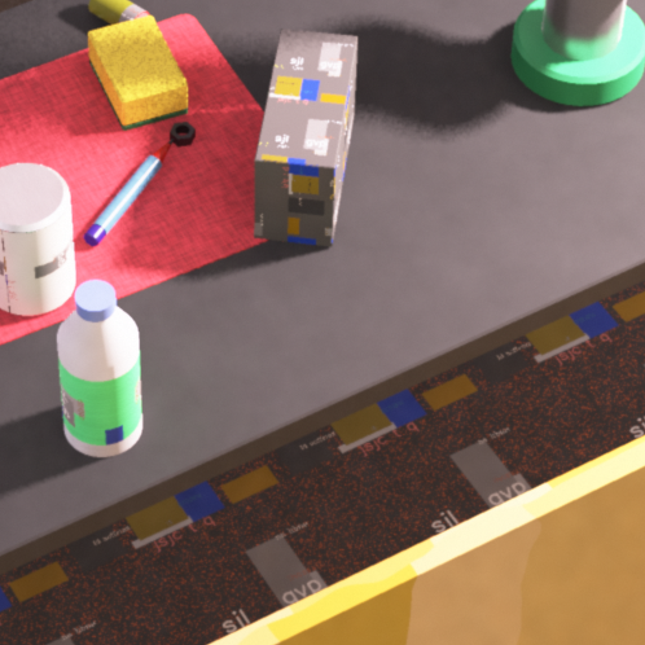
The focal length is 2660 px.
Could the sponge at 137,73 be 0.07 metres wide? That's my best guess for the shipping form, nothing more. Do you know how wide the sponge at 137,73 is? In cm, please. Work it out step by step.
Depth ≈ 228.5 cm
Opposite edges: (103, 90), (171, 56)
Apparent size = sqrt((171 - 103)^2 + (90 - 56)^2) = 76 px
Real size = depth * apparent size / focal length = 228.5 * 76 / 2660 = 6.5 cm
